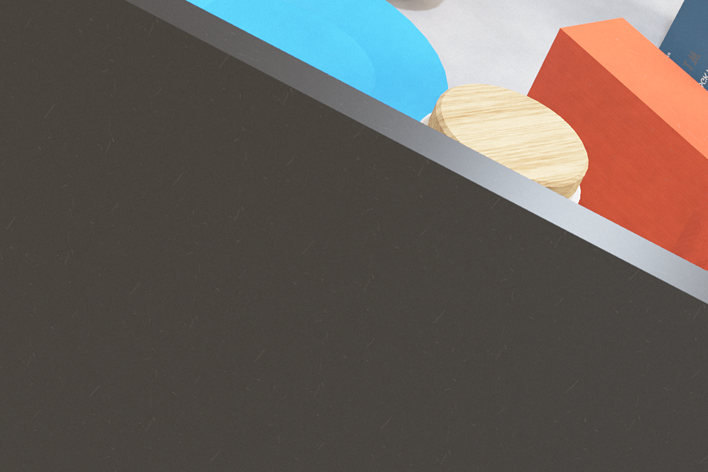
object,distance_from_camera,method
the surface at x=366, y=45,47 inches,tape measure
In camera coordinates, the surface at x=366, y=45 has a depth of 47 inches.
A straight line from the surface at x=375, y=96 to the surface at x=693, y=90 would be 6.4 inches long.
